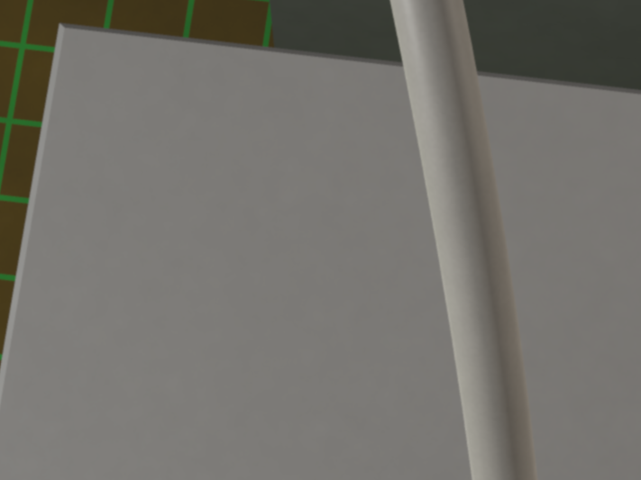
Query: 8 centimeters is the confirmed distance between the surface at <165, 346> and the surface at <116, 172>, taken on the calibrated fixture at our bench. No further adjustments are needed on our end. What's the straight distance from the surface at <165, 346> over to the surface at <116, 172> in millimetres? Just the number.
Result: 80
